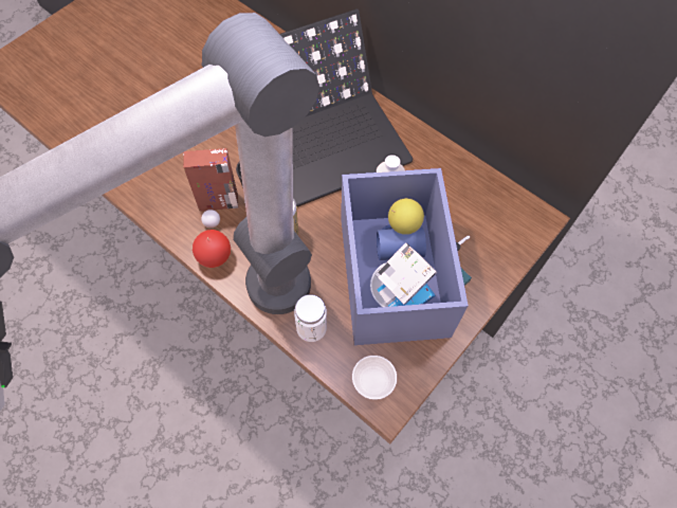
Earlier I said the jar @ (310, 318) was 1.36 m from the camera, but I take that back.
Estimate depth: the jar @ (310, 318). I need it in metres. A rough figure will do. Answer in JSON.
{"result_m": 1.15}

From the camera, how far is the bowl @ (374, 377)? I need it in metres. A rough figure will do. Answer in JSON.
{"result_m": 1.21}

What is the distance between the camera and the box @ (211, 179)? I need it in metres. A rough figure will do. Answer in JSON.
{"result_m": 1.28}

